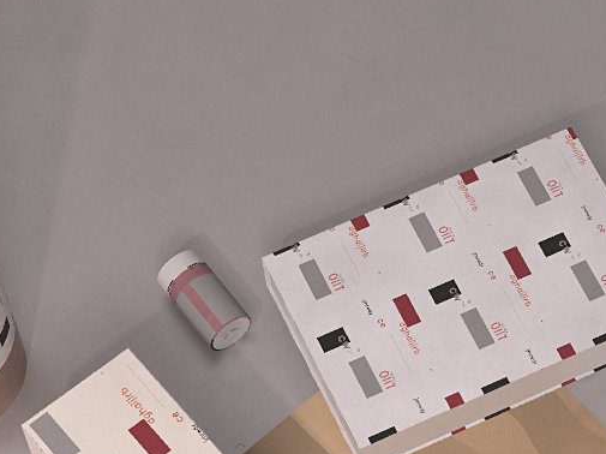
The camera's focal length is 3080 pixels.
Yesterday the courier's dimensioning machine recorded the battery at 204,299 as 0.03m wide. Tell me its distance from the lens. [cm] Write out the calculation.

Actual span ≈ 3.0 cm, as given
Endpoints: (184, 315), (223, 284)
Span in the image = sqrt((223 - 184)^2 + (315 - 284)^2) = 50 px
Depth = focal length * actual span / span in the image = 3080 * 3.0 / 50 = 184.8 cm
